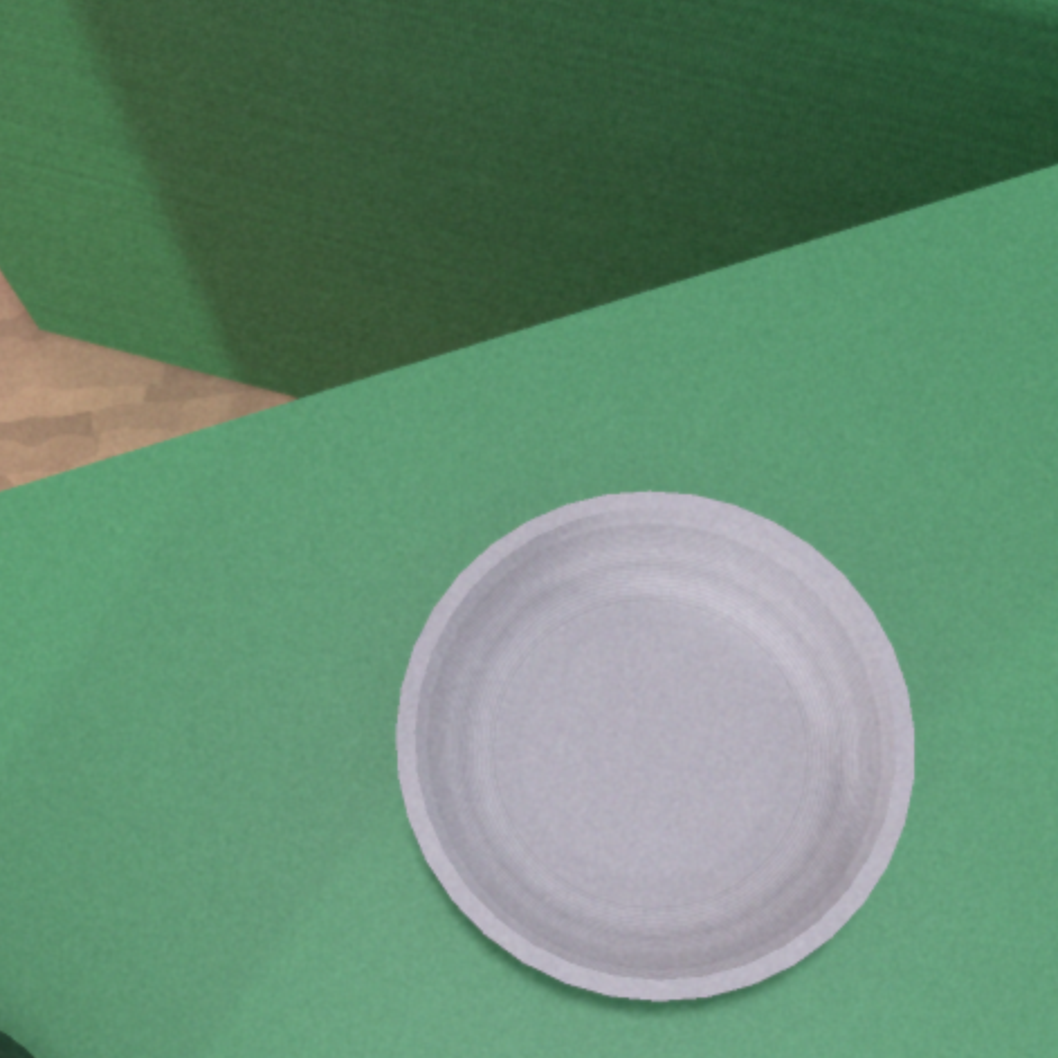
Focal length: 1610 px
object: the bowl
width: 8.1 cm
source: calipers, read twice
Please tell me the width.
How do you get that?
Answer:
Physical span = 8.1 cm (as stated)
Answer: 8.1 cm
